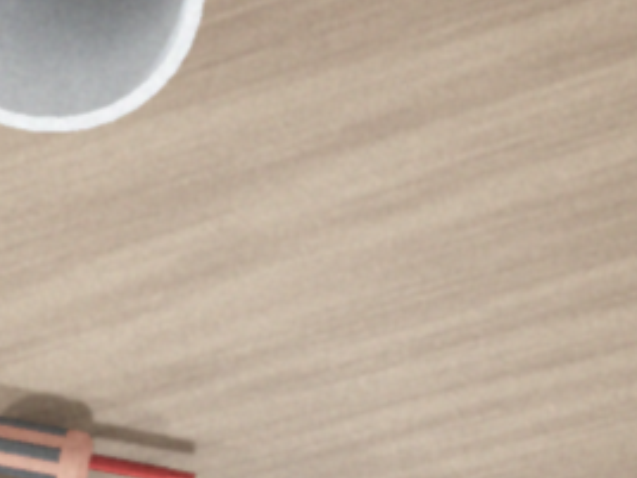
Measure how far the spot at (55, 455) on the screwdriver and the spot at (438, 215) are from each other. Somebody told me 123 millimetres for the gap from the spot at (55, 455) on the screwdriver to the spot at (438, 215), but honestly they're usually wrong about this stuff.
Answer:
160 millimetres
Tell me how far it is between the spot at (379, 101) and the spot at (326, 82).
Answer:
18 millimetres
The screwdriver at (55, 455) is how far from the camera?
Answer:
353 millimetres
